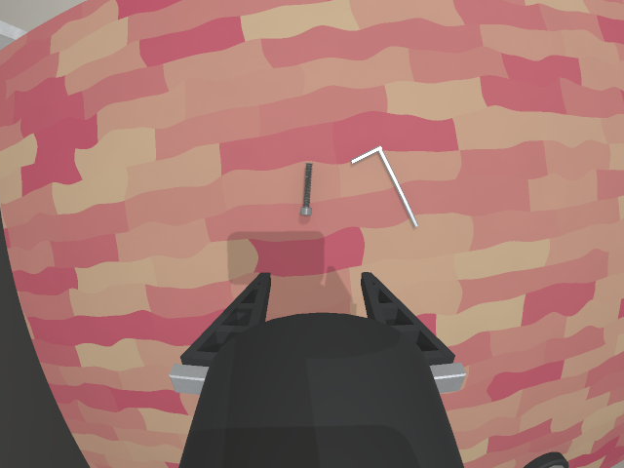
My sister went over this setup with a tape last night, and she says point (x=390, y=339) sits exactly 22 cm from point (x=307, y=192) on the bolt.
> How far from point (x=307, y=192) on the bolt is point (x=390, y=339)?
From what you told me, 22 cm.
